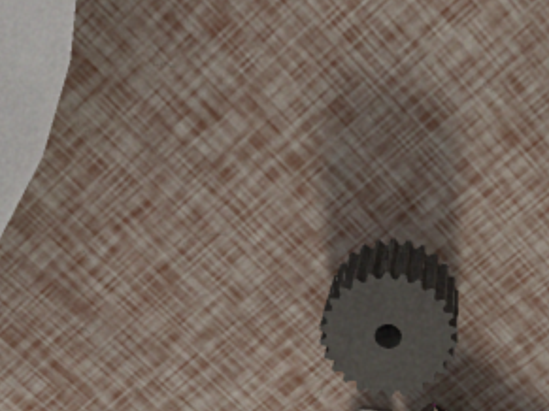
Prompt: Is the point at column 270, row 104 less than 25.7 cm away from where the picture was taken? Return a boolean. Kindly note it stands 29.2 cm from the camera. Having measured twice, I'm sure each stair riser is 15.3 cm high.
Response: False

